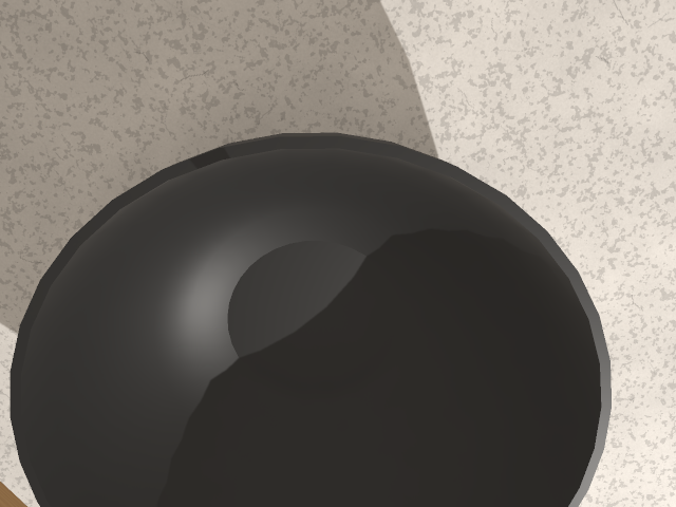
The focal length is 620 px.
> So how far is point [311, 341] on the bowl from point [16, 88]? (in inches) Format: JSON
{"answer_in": 5.6}
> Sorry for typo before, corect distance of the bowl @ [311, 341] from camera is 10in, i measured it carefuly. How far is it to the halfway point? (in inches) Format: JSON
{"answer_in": 5}
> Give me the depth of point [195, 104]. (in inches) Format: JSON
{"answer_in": 8.8}
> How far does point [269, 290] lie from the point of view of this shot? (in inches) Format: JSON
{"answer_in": 9.7}
